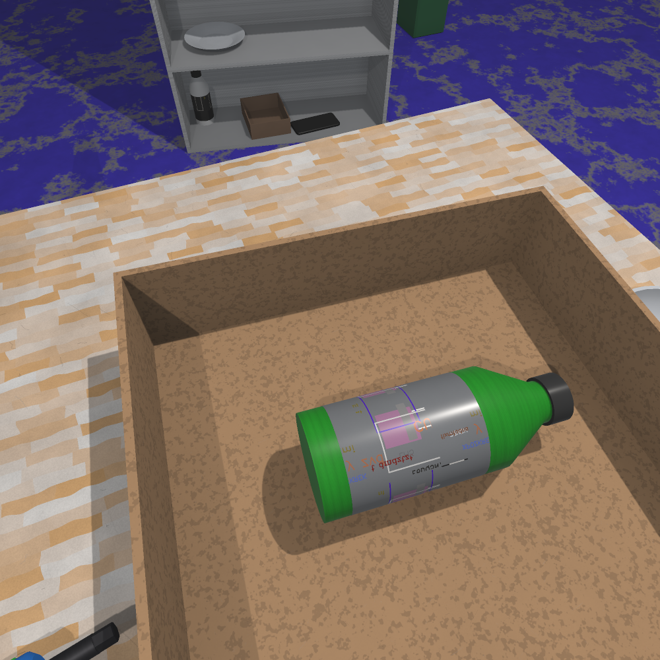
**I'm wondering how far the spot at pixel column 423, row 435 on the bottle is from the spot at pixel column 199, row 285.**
It comes to 175 mm.

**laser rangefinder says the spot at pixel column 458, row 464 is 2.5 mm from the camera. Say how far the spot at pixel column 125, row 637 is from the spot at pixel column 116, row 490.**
Roughly 81 mm.

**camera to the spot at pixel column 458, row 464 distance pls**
That 2.5 mm doesn't fit this picture. I'd estimate 271 mm.

